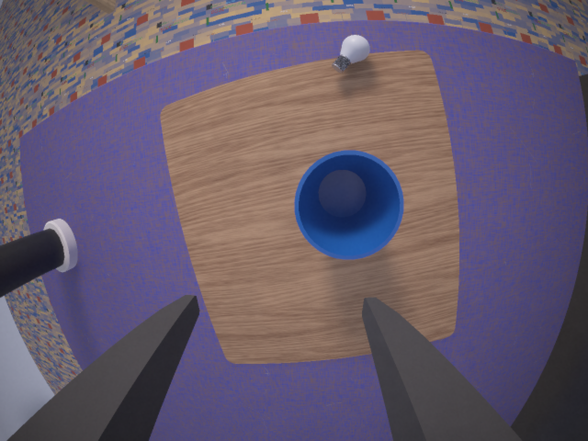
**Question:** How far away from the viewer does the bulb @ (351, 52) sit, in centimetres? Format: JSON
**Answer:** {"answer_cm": 20.6}

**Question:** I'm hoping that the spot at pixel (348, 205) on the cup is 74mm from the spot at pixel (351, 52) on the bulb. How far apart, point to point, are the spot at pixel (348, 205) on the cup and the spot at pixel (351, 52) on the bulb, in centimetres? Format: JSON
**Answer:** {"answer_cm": 15}

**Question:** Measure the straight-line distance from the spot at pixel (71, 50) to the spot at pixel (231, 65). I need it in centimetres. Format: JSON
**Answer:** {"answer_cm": 217.9}

